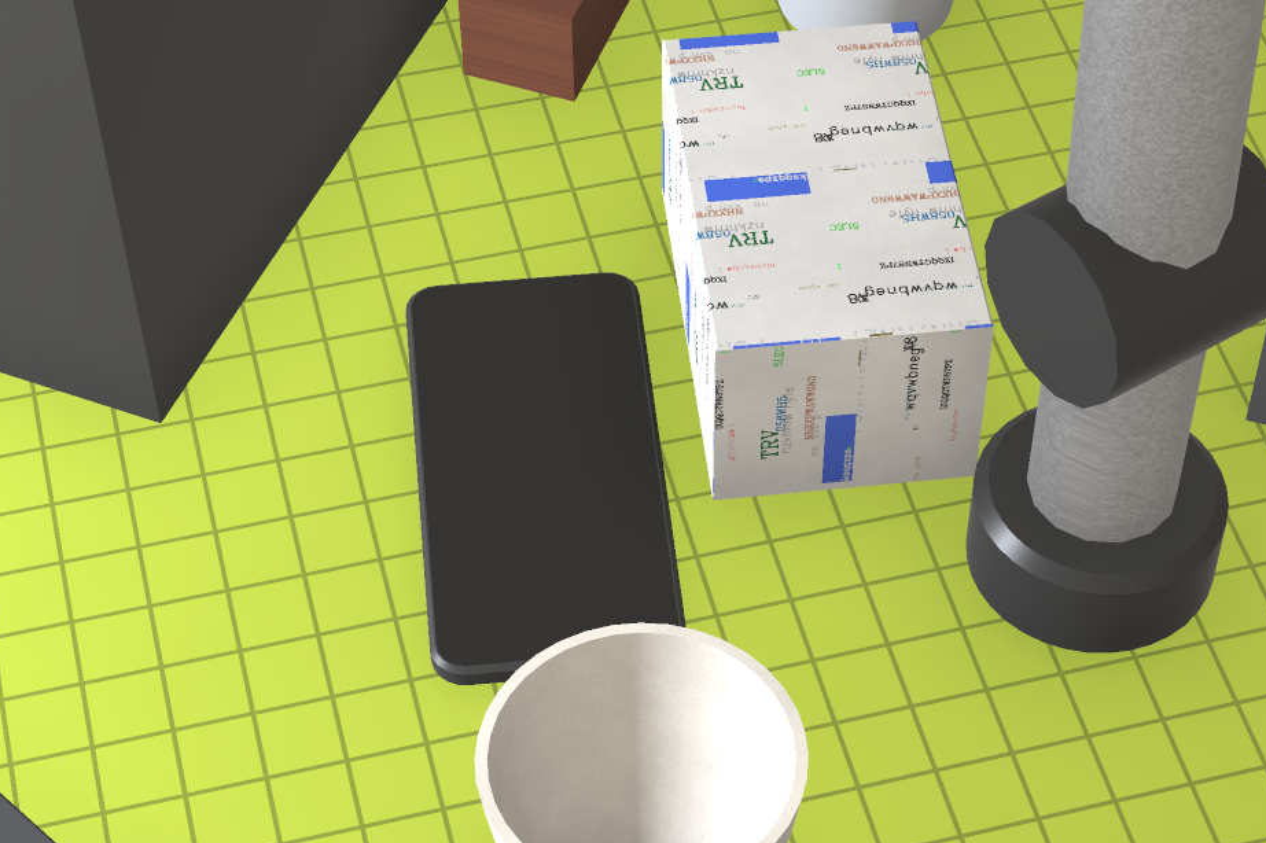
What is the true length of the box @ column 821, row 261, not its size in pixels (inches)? 5.6 inches end to end.
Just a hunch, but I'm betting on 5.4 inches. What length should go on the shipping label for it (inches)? That's around 5.6 inches.
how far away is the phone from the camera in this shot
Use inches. Depth: 33.8 inches.
